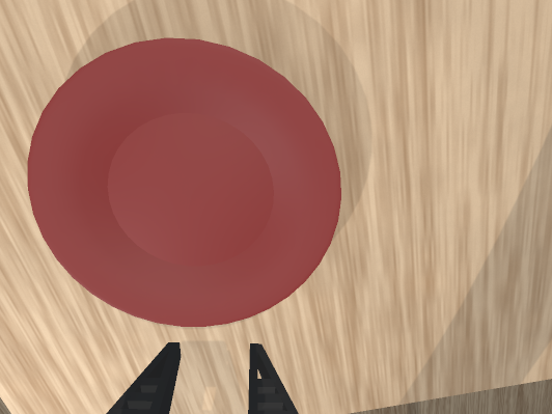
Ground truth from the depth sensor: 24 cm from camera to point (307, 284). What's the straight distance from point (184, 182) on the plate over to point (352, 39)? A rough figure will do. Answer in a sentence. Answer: As the crow flies, point (184, 182) on the plate to point (352, 39) is 12 cm.
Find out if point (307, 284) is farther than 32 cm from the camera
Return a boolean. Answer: False
